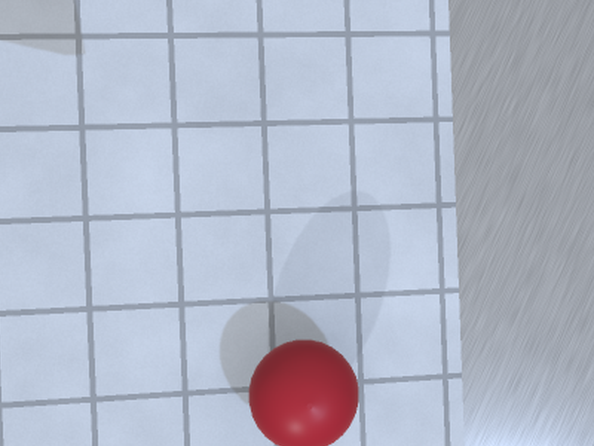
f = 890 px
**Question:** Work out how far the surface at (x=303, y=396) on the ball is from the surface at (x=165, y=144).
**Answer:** 10.8 centimetres.

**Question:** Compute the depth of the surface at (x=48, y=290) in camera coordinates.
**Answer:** 33.2 centimetres.

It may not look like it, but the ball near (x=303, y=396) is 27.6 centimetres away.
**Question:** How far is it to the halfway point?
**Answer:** 13.8 centimetres.

